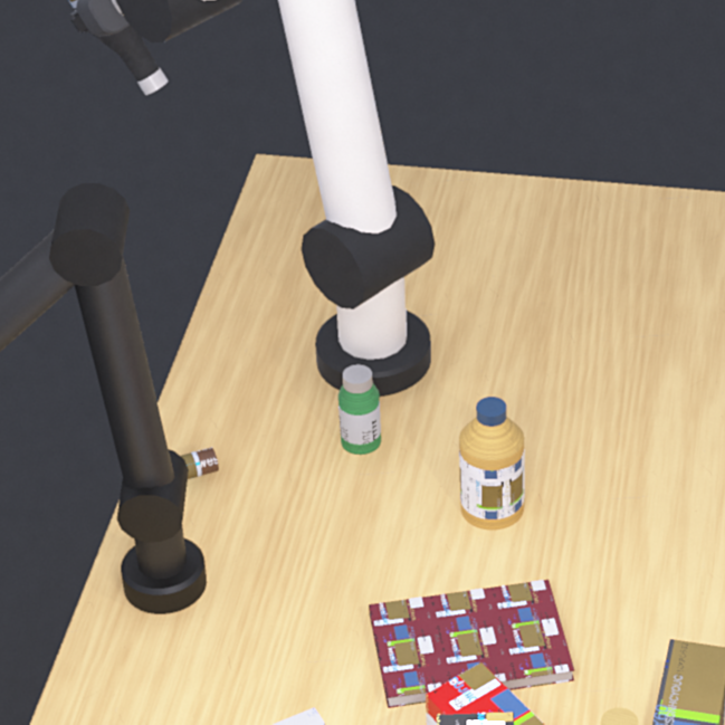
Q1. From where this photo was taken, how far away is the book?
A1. 2.18 m

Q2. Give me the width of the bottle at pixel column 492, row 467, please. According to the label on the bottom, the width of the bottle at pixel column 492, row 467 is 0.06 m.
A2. 0.06 m

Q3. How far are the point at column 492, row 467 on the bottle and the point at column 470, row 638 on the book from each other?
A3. 0.17 m

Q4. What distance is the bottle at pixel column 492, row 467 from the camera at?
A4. 2.16 m

